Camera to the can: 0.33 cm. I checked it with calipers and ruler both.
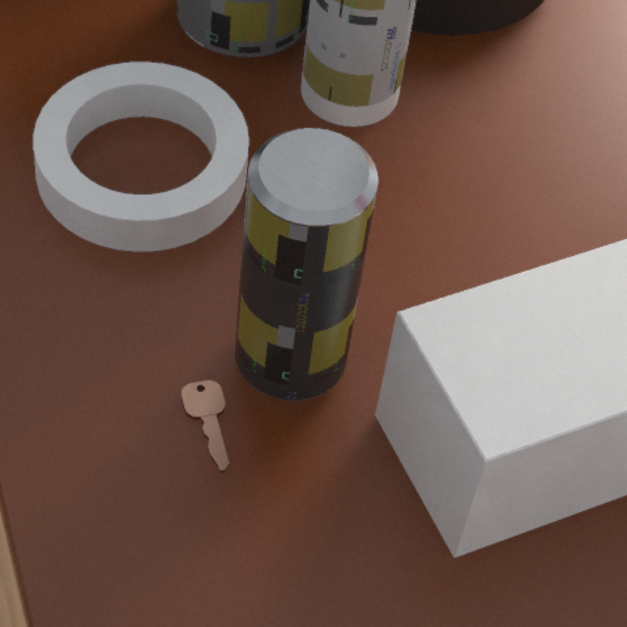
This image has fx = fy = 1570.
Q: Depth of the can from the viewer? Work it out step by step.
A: 0.33 cm can't be right, so I'll go by the picture.
Actual size ≈ 5.1 cm
Edges: (242, 259), (362, 269)
Size in pixels = √((362 − 242)² + (269 − 259)²) = 120 px
Distance = focal length × actual size / size in pixels = 1570 × 5.1 / 120 = 66.7 cm
